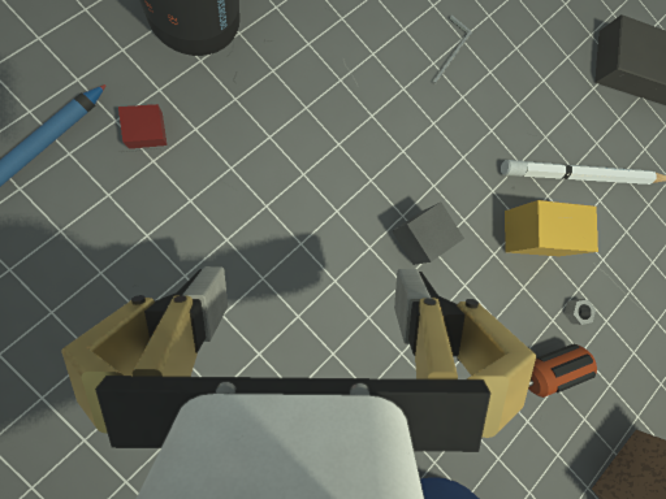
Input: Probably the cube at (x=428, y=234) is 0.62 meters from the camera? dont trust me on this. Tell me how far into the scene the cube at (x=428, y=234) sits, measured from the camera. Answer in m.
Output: about 0.226 meters
